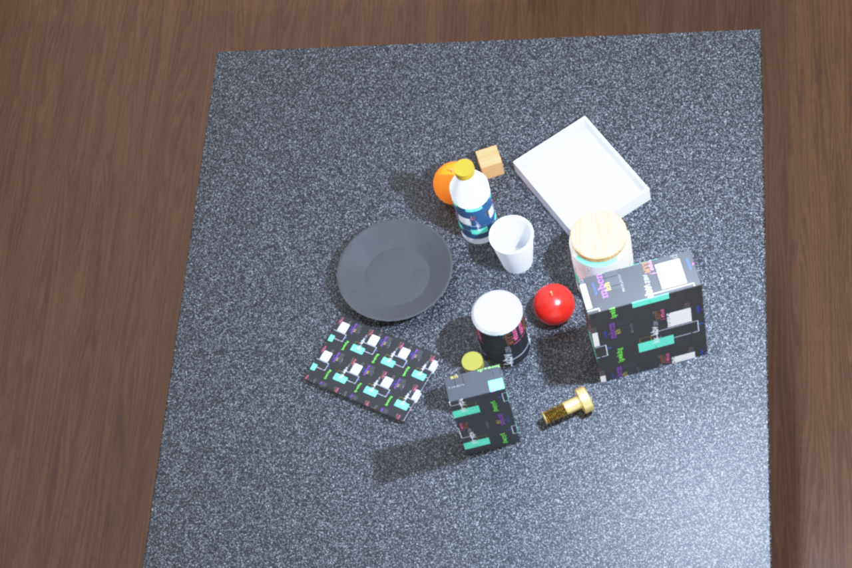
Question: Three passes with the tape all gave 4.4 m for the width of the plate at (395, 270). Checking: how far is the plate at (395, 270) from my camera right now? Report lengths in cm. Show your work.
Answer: 4.4 m can't be right, so I'll go by the picture.
True size ≈ 17.6 cm
Edge pixels: (337, 270), (452, 270)
Apparent size = 452 − 337 = 115 px
Focal length ≈ 1970 px
Depth = focal length × true size / apparent size = 1970 × 17.6 / 115 = 301.5 cm
